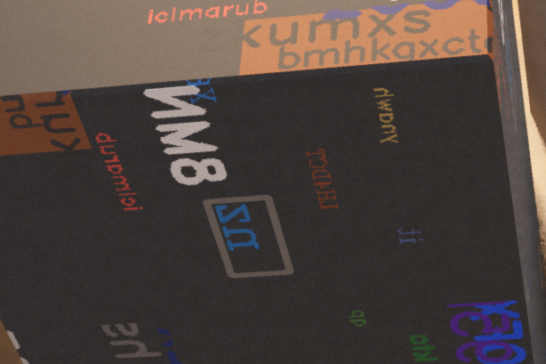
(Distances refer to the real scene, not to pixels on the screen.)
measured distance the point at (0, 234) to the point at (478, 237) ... 8.2 centimetres
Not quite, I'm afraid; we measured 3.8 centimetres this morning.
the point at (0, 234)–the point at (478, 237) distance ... 3.8 centimetres
